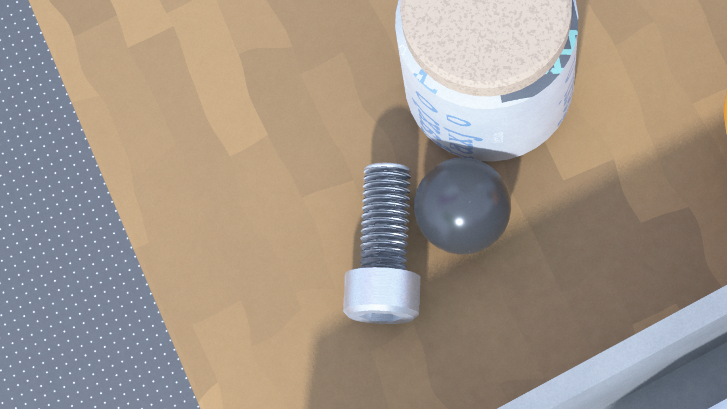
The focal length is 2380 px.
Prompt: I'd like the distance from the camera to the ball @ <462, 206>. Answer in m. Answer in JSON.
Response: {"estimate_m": 0.954}

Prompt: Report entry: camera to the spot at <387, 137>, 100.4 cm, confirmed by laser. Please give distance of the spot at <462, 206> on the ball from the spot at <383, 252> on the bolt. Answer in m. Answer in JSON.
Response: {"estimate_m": 0.039}

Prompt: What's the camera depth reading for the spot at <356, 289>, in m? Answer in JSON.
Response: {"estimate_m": 0.96}

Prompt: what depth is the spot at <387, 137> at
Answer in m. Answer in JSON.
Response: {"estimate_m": 1.004}

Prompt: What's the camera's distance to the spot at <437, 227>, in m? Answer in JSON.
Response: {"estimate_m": 0.96}

